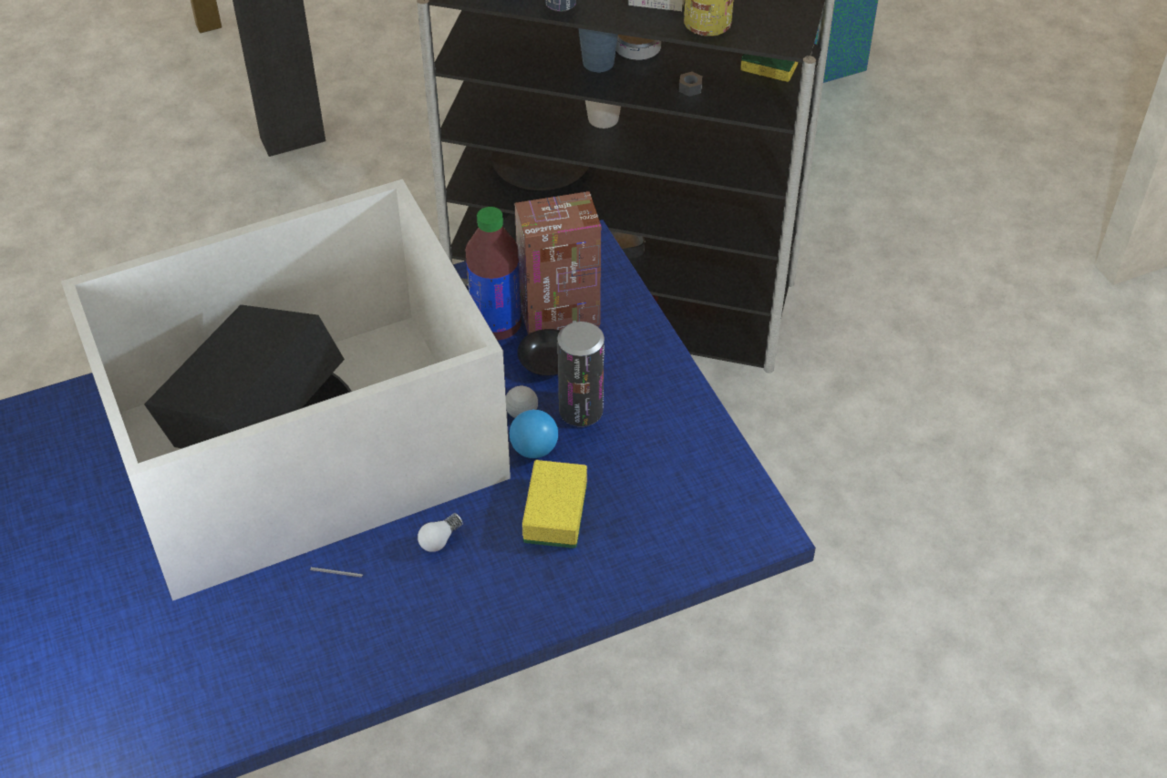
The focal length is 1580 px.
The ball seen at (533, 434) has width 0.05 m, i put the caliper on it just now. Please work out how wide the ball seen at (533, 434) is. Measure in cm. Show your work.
Physical size = 5.0 cm (as stated)
No estimate is needed, so the answer is 5.0 cm.
